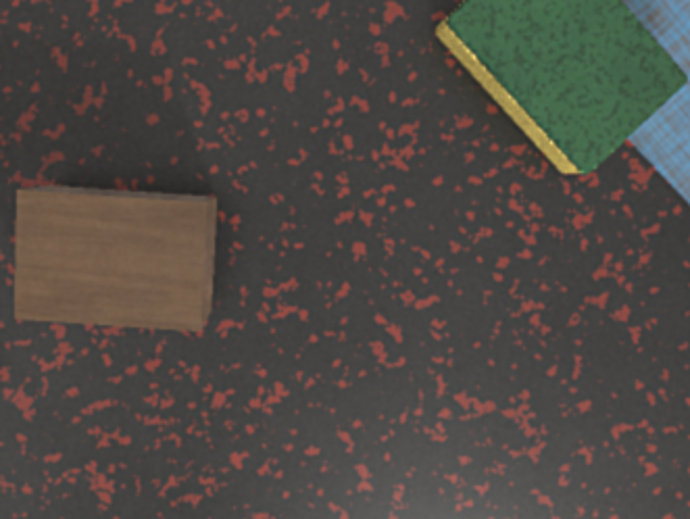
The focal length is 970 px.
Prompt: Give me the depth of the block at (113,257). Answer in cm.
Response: 37.9

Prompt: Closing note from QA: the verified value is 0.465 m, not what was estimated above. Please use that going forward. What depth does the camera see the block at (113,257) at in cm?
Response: 46.5

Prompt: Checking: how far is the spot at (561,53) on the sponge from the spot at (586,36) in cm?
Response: 1.4

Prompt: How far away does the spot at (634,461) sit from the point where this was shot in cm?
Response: 55.7

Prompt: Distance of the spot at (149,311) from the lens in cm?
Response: 46.9

